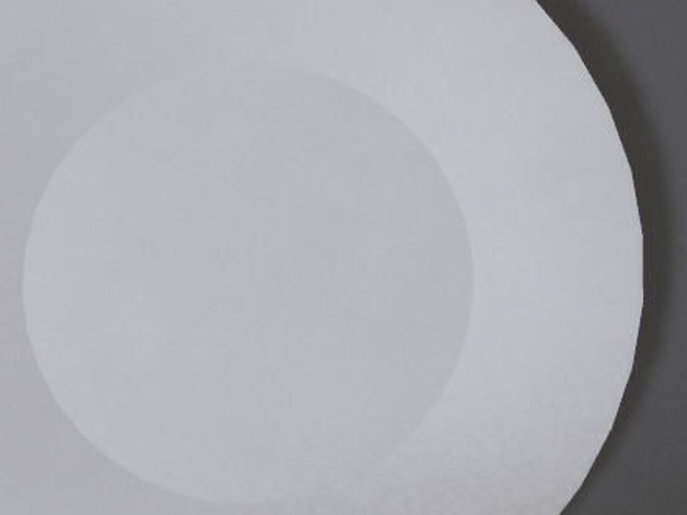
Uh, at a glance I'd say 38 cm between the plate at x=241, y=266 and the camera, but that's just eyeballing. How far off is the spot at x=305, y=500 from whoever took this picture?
Estimated at 32.7 cm.
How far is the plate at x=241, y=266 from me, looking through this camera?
It's roughly 31.2 cm from the lens.
